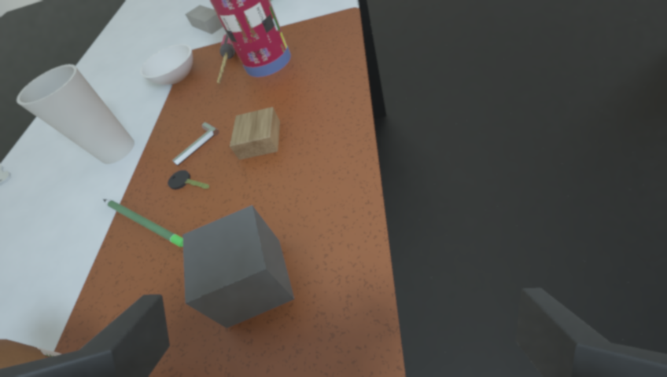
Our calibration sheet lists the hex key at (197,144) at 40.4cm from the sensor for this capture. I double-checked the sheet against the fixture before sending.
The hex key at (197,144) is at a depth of 40.4cm.
